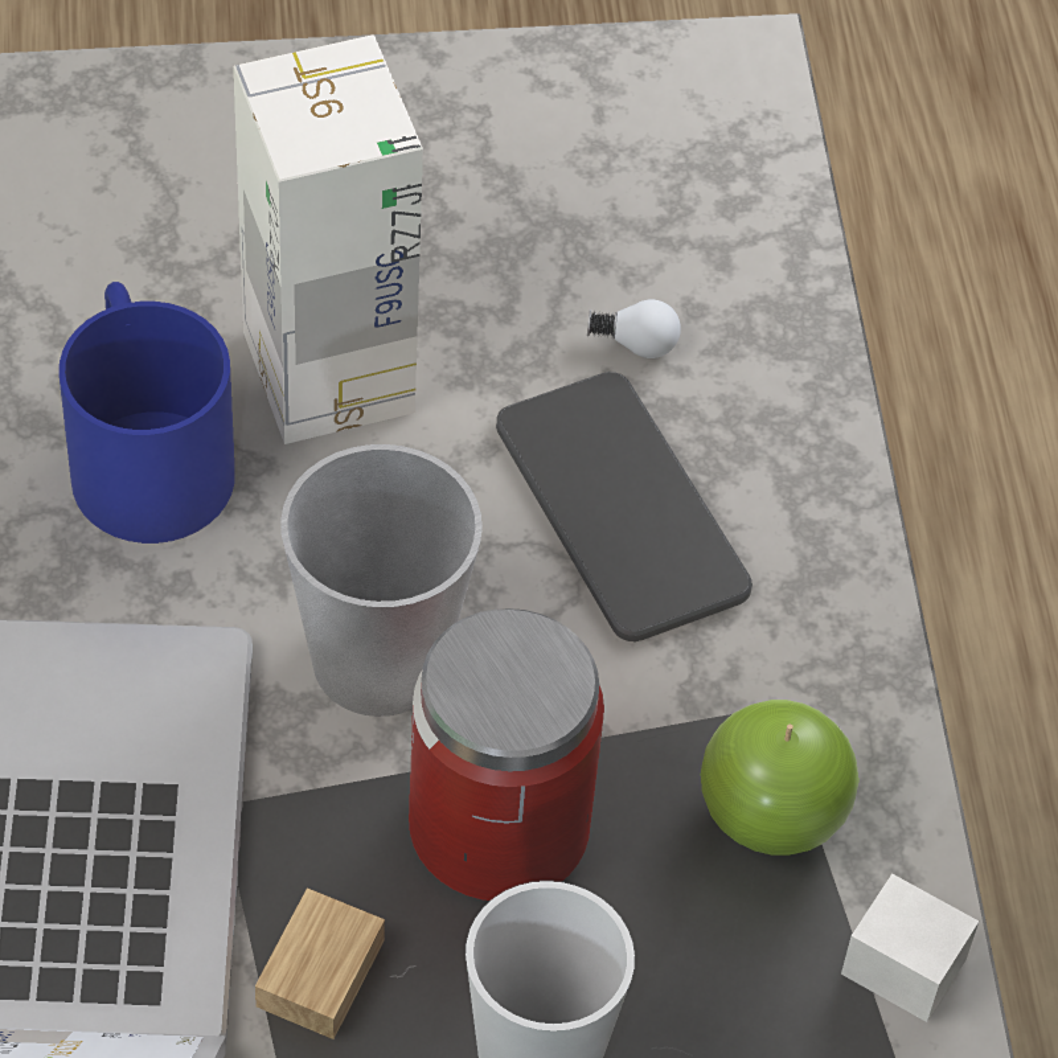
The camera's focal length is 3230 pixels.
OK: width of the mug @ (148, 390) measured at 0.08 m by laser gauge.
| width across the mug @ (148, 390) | 0.08 m |
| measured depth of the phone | 1.59 m |
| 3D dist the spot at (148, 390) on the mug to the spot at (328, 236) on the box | 0.16 m |
